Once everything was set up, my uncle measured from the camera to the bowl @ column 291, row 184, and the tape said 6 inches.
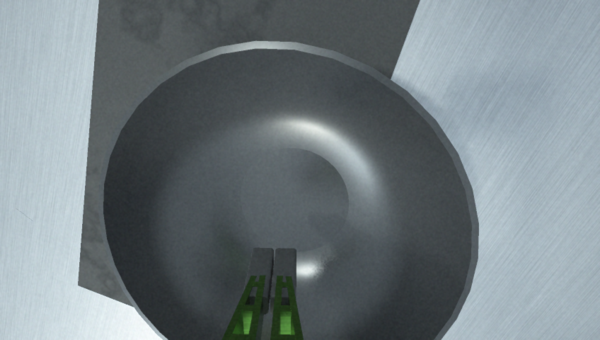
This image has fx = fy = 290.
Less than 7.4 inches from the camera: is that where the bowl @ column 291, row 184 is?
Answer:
Yep
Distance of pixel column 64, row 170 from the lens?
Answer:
Around 7 inches
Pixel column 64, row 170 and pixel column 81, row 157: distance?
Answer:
Around 0.6 inches
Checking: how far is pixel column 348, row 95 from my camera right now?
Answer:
Around 4.5 inches
